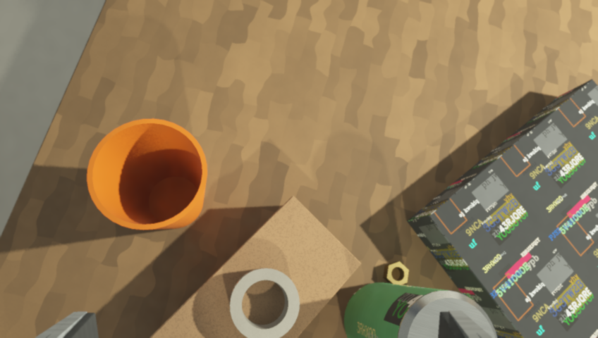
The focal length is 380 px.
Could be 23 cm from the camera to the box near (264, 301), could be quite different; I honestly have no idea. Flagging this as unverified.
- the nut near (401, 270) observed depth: 35.1 cm.
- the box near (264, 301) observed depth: 28 cm.
